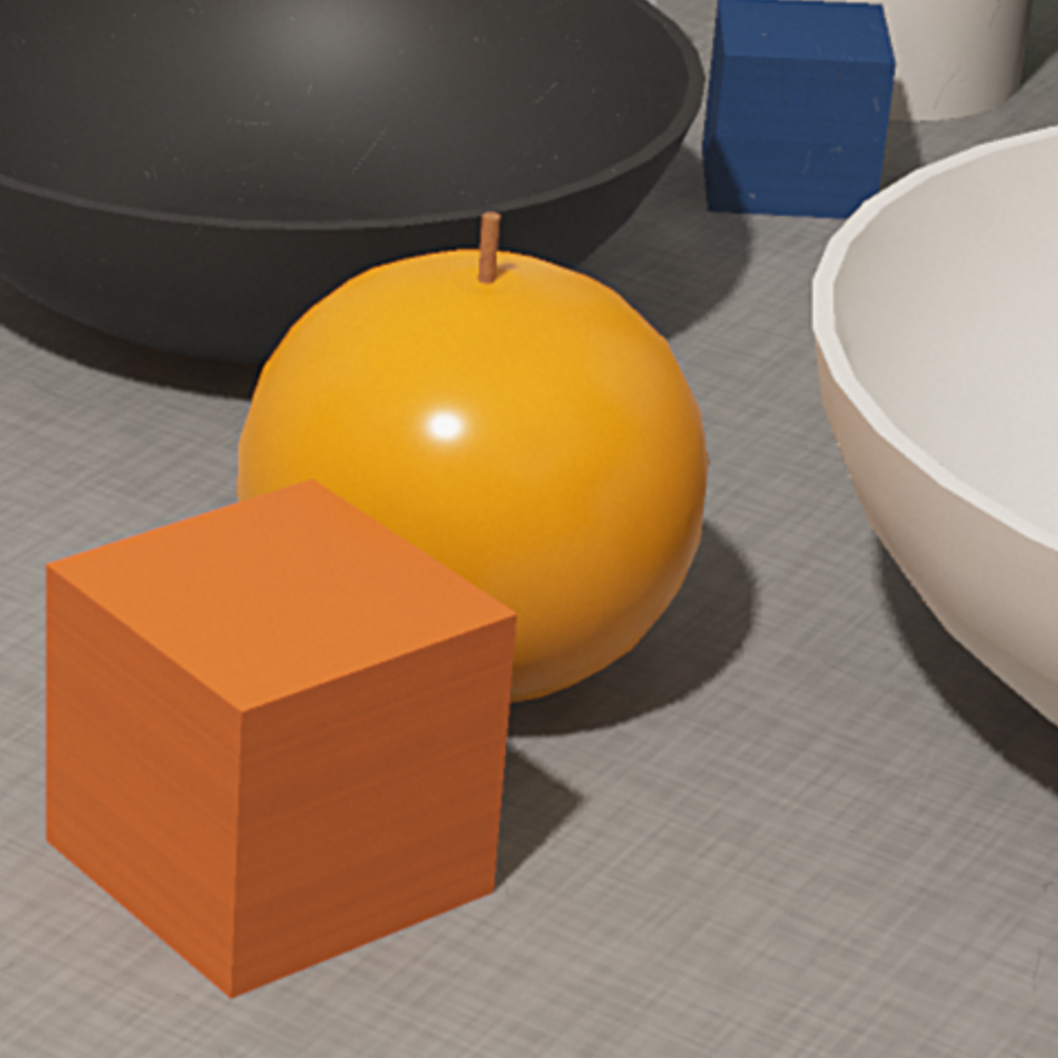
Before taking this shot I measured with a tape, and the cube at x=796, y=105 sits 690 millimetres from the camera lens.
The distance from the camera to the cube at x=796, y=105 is 690 millimetres.
